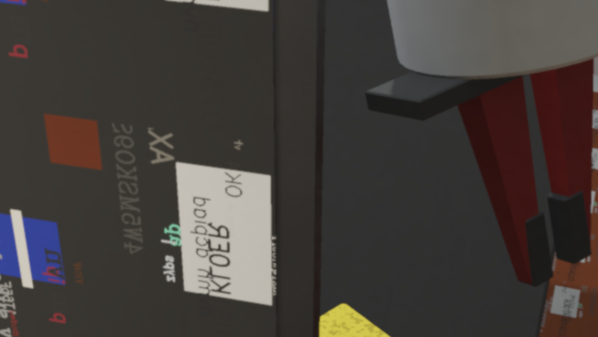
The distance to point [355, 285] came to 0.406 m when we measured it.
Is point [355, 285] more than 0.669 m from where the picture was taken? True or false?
False.
